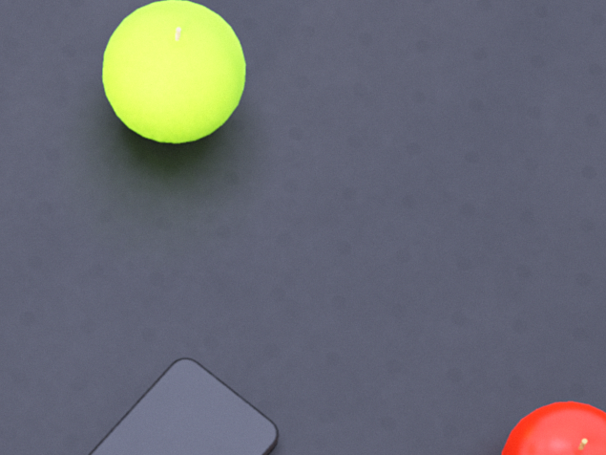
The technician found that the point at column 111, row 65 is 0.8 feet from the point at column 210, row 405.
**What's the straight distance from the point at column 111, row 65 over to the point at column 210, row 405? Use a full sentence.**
As the crow flies, the point at column 111, row 65 to the point at column 210, row 405 is 0.8 feet.

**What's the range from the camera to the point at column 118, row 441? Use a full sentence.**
Along the camera's viewing axis, the point at column 118, row 441 is 5.4 feet out.

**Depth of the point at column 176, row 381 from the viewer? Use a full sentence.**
In camera coordinates, the point at column 176, row 381 has a depth of 5.5 feet.

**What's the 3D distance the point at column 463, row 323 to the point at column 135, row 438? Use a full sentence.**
The 3D distance between the point at column 463, row 323 and the point at column 135, row 438 comes to 0.8 feet.

